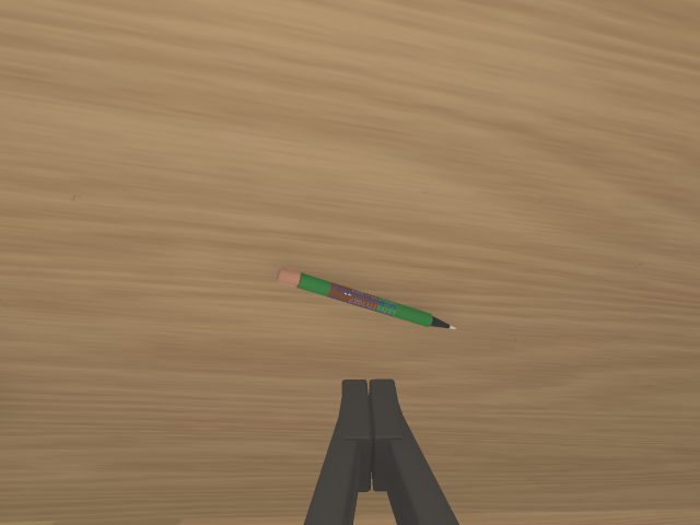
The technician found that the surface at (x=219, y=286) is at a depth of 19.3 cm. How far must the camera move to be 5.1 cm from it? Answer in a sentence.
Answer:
It works out to 14.2 cm.
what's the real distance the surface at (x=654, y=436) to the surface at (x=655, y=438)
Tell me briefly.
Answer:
0.3 cm
